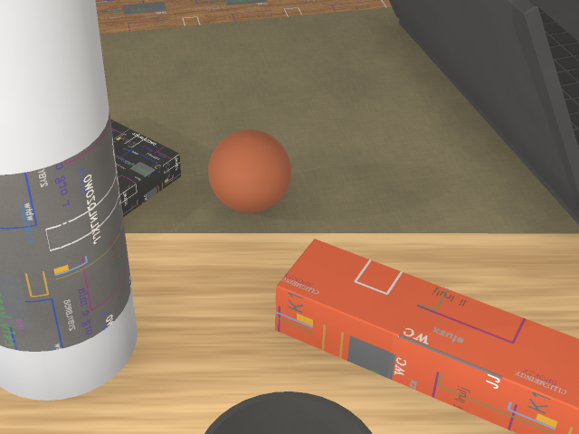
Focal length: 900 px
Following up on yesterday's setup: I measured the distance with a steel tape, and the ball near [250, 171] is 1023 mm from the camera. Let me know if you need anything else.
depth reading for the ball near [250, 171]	1023 mm
